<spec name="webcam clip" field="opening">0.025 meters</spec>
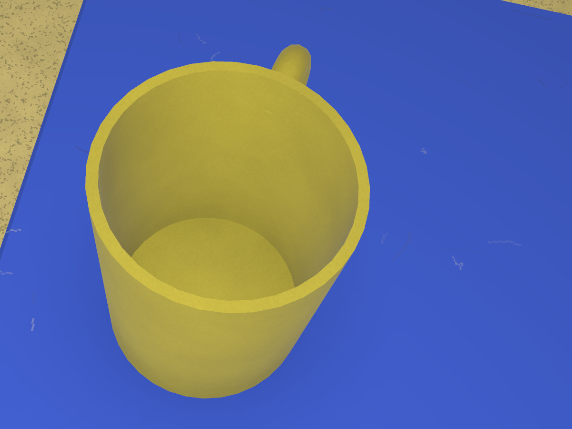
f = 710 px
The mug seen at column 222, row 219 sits 0.278 meters from the camera.
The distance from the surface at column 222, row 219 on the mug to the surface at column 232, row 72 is 0.093 meters.
